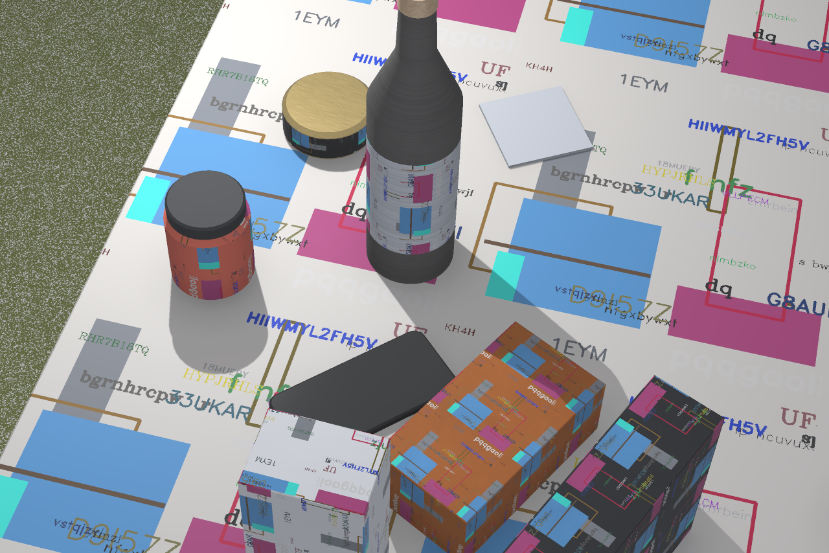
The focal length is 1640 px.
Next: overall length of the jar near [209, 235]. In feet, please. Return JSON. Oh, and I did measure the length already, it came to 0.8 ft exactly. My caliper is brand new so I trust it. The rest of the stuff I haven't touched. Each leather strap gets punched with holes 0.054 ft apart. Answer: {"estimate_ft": 0.8}
